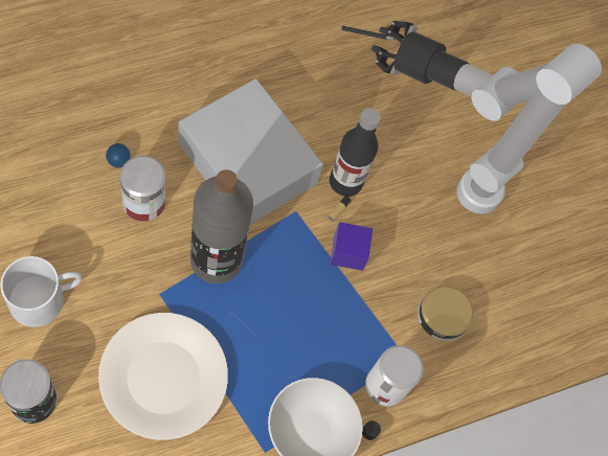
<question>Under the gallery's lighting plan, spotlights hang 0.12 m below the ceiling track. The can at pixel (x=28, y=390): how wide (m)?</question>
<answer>0.07</answer>
